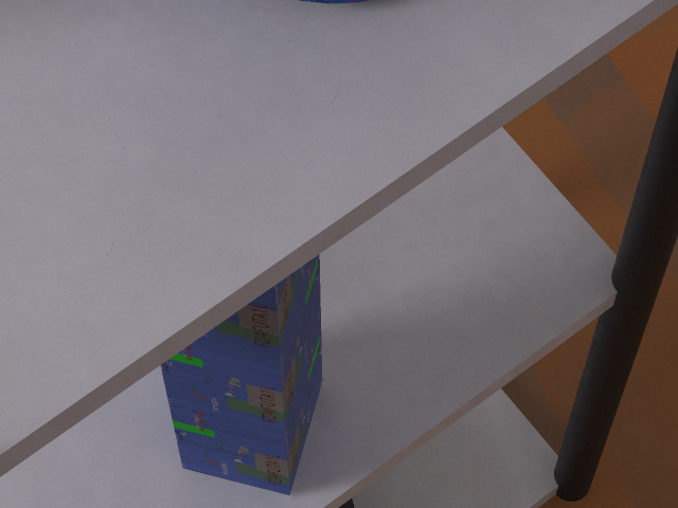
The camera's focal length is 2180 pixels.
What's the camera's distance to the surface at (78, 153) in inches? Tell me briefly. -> Looks like 22.2 inches.
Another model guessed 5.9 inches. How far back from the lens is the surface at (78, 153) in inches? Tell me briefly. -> It's roughly 22.2 inches from the lens.
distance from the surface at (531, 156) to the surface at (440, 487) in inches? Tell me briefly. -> Just about 7.3 inches.
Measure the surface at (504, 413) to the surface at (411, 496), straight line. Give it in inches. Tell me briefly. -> About 2.4 inches, straight-line.
